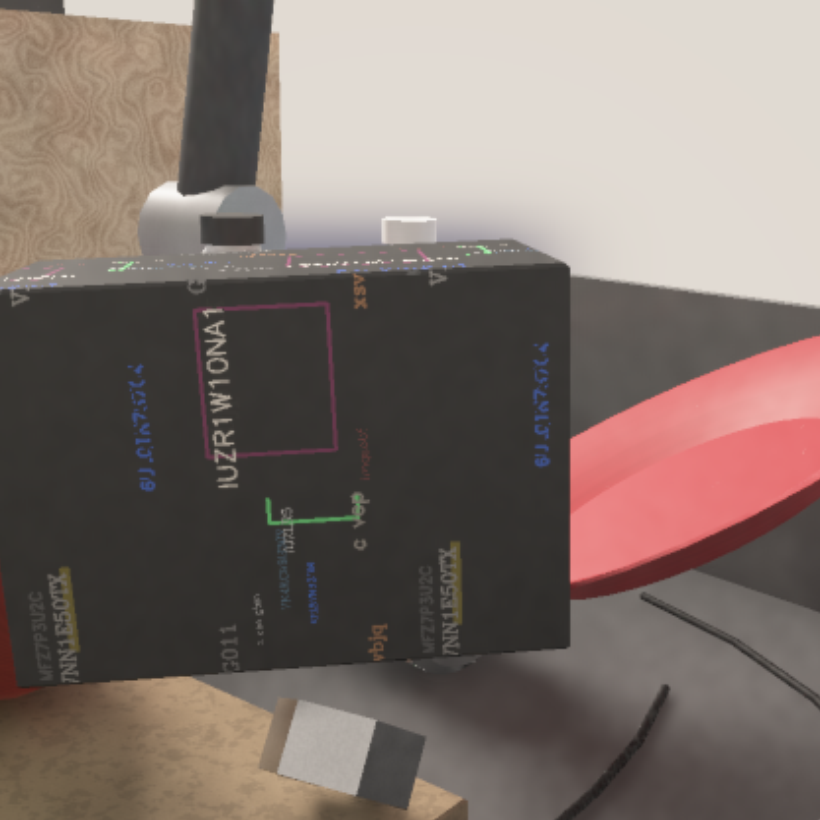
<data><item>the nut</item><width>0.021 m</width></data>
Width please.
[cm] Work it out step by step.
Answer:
True size ≈ 2.1 cm (as stated)
Answer: 2.1 cm
